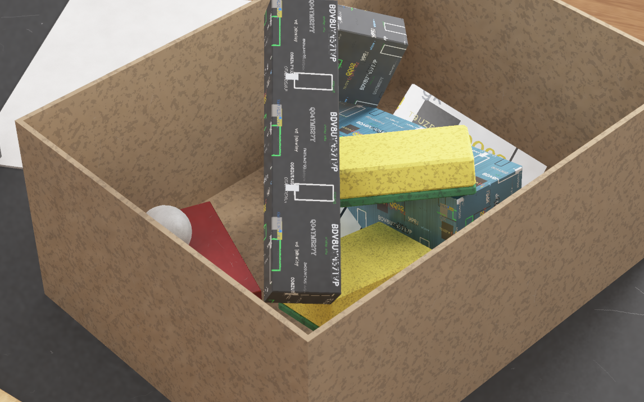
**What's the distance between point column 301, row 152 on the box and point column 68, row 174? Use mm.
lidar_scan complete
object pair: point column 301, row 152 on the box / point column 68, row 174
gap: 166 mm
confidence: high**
166 mm

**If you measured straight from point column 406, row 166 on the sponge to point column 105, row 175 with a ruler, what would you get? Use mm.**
roughly 253 mm

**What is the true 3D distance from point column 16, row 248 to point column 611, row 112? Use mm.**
roughly 490 mm

